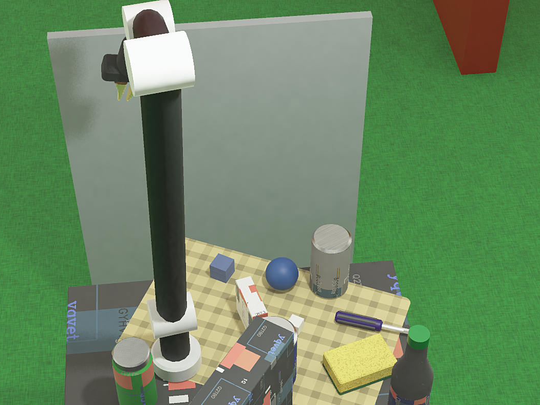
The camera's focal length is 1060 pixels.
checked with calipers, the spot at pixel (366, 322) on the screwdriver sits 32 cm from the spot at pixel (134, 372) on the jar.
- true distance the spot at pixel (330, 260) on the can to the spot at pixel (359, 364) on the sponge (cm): 14
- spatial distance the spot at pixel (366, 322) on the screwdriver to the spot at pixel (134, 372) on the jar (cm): 32
